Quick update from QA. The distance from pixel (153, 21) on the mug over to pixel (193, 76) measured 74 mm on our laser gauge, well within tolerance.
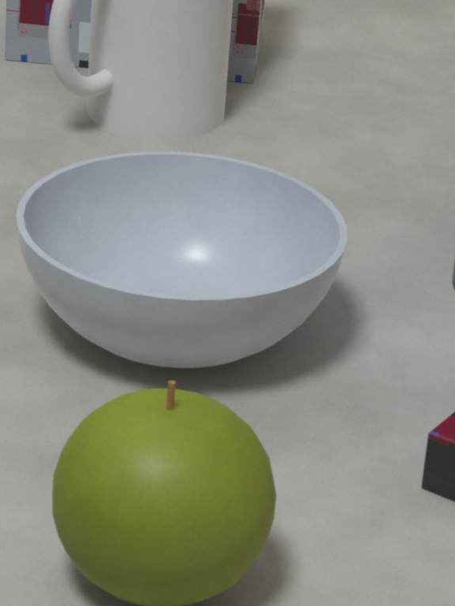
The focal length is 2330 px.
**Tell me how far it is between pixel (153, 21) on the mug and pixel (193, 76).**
74 mm

